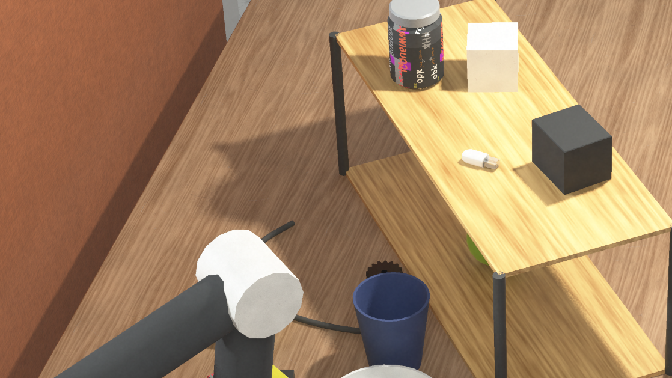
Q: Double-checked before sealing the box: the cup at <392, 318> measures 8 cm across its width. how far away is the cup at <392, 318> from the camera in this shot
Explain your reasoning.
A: Physical size: about 8.0 cm (from the question)
Edge pixels: (357, 317), (426, 322)
Apparent size = sqrt((426 - 357)^2 + (322 - 317)^2) = 69 px
Focal length: about 2300 px
Distance = focal length * physical size / apparent size = 2300 * 8.0 / 69 = 266.7 cm
